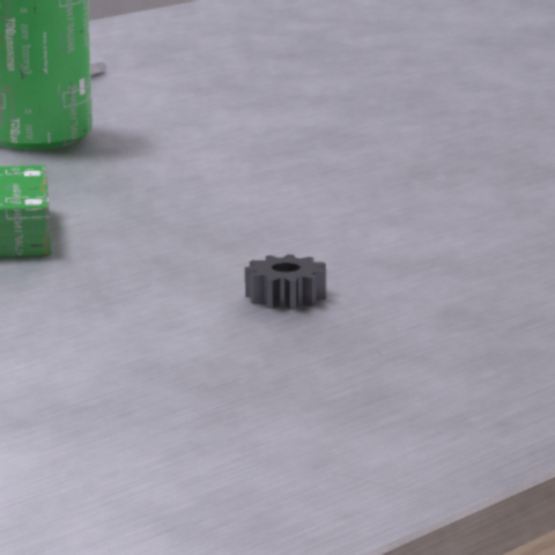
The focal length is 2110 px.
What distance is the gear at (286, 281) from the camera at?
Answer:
Roughly 111.4 centimeters from the viewpoint.
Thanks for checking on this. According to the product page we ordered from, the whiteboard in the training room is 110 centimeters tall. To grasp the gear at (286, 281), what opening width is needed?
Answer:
Just about 4.3 centimeters.
